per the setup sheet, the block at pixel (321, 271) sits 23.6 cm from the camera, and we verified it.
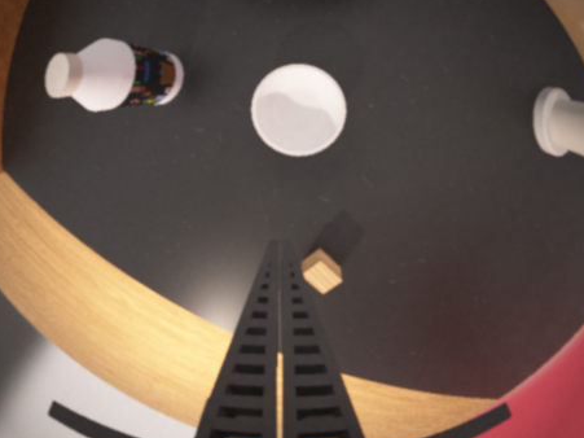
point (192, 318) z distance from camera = 125.4 cm
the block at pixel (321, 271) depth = 23.6 cm
